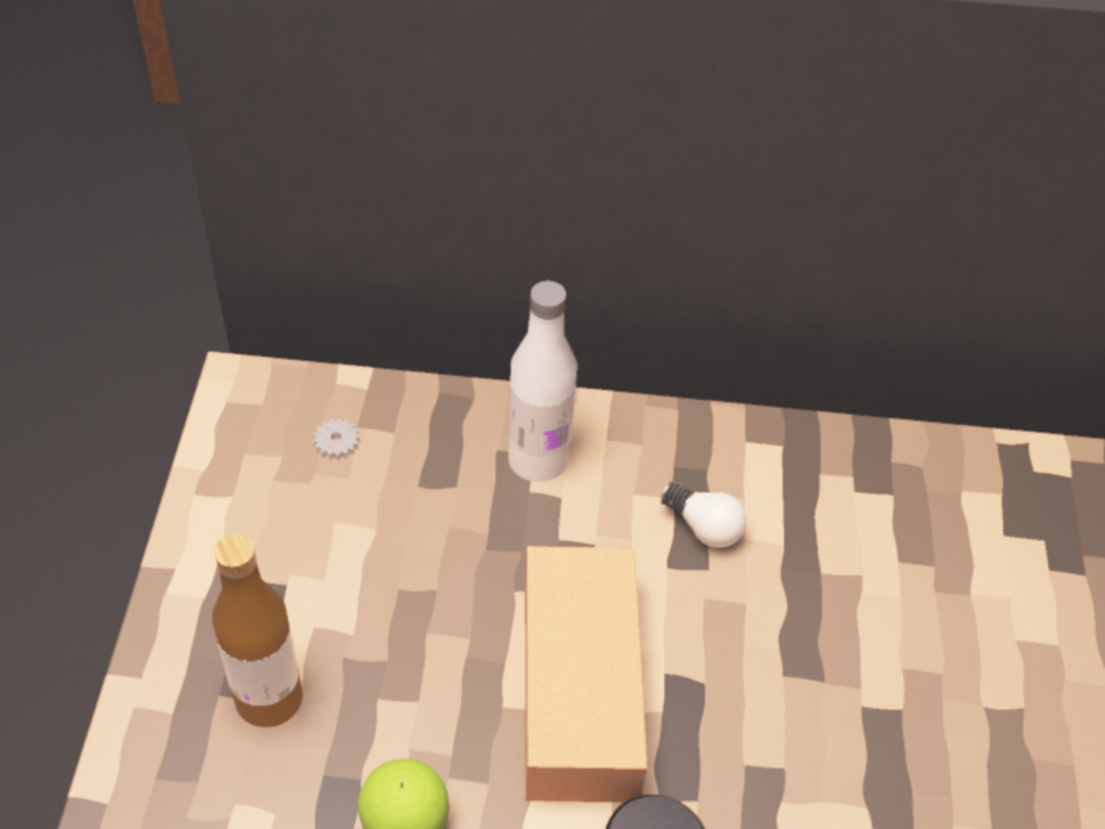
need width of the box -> 0.1 m.
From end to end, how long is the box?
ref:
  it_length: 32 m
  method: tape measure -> I think there's been a mix-up: it looks like 0.22 m, not 32 m.
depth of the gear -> 1.45 m.
